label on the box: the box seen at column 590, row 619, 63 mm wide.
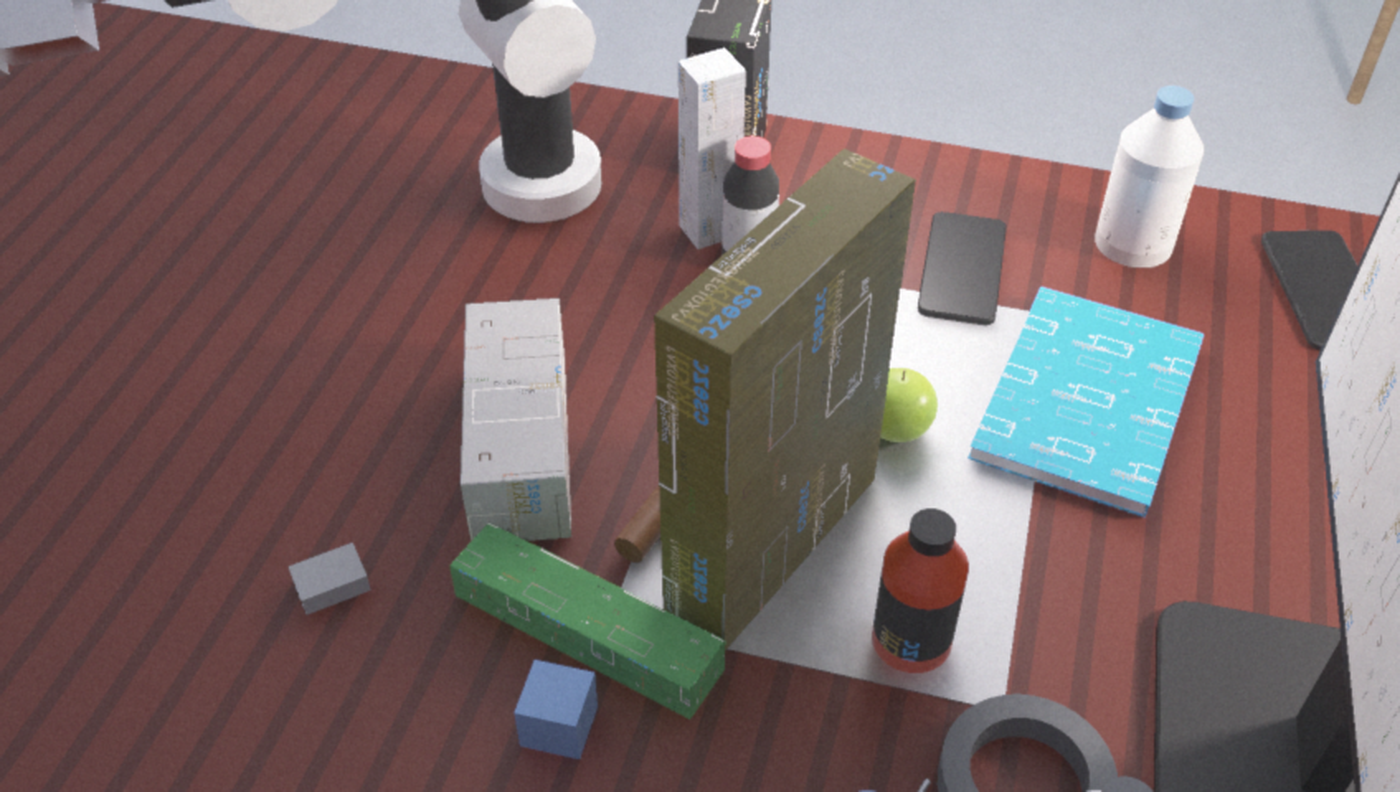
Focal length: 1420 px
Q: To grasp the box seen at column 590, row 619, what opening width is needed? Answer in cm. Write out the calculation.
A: Actual size: about 6.3 cm (given)
Answer: 6.3 cm
